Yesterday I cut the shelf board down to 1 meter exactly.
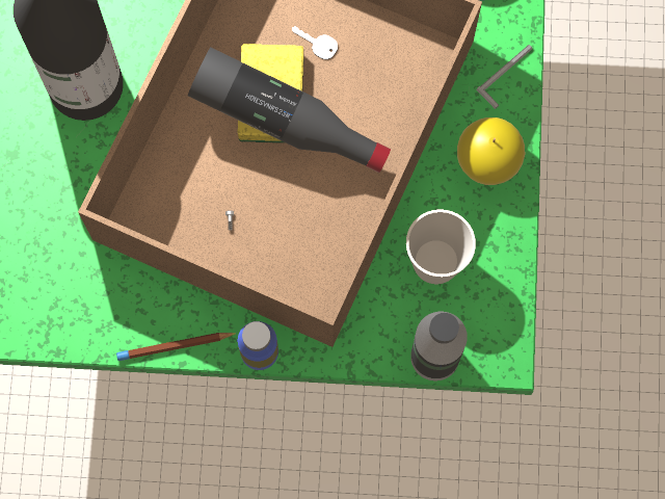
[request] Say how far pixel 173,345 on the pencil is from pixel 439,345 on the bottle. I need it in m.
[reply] 0.32
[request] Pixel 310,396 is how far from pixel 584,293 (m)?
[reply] 0.47
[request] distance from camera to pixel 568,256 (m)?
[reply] 2.81
